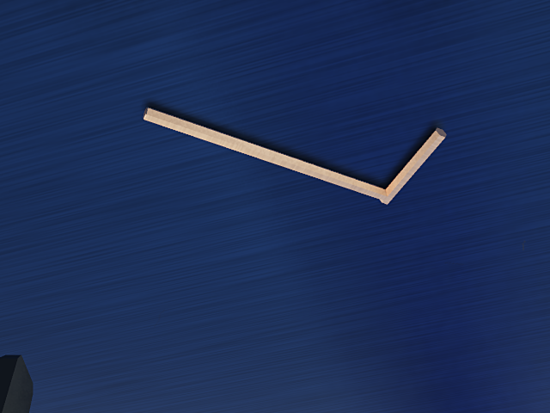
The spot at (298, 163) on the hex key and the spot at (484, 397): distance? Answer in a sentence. The spot at (298, 163) on the hex key and the spot at (484, 397) are 0.139m apart.
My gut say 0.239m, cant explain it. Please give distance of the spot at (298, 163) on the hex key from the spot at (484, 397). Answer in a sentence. Measured in 3D, the distance from the spot at (298, 163) on the hex key to the spot at (484, 397) is 0.139m.
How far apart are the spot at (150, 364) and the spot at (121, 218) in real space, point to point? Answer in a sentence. The Euclidean distance from the spot at (150, 364) to the spot at (121, 218) measures 0.07m.
